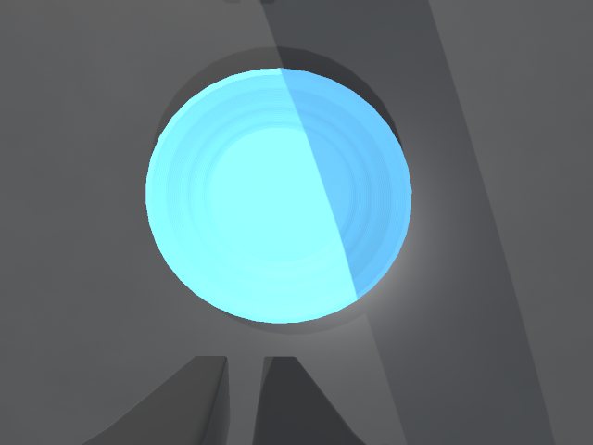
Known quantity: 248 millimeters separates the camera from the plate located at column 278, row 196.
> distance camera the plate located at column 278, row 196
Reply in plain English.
That's 248 millimeters.
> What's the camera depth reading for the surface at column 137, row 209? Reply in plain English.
The depth is 256 millimeters.
